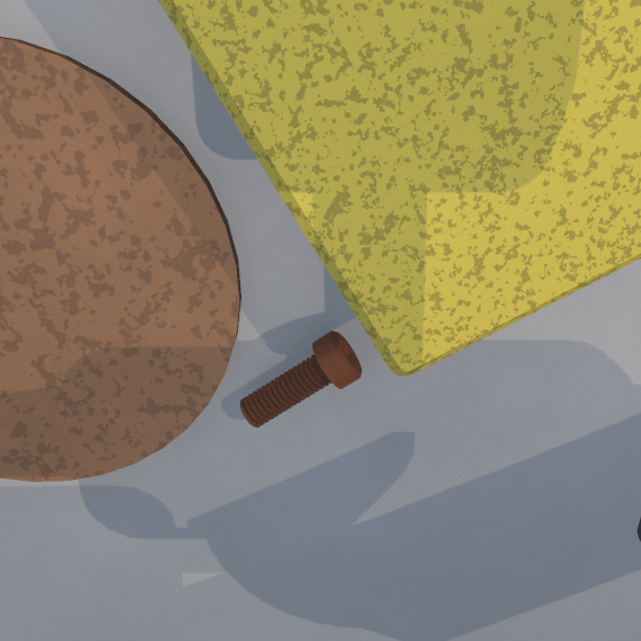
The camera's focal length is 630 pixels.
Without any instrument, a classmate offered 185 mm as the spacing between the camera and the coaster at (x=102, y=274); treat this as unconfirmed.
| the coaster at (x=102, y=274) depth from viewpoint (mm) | 135 |
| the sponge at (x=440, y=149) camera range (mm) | 93 |
